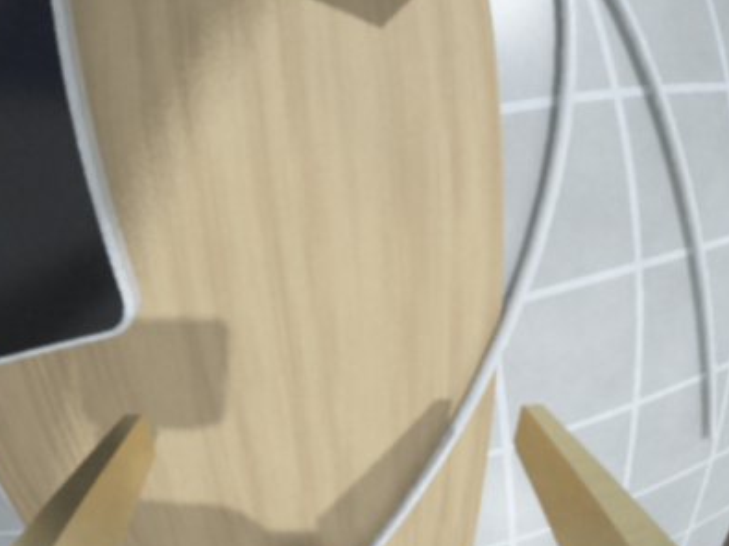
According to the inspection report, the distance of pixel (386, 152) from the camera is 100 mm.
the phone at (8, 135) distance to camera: 83 mm
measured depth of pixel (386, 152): 100 mm
